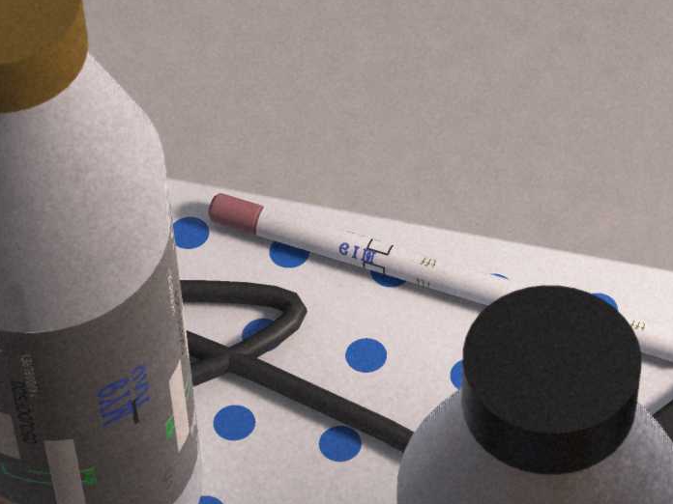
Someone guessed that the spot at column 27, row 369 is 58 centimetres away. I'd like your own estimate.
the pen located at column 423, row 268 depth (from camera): 62 centimetres.
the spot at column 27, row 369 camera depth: 51 centimetres.
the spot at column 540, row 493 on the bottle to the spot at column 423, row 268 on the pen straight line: 18 centimetres.
